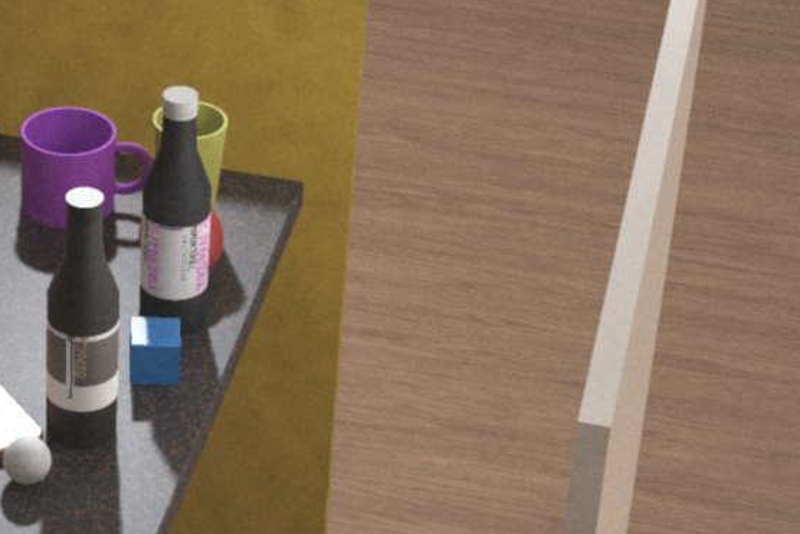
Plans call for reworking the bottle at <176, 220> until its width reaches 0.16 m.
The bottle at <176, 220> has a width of 0.06 m.
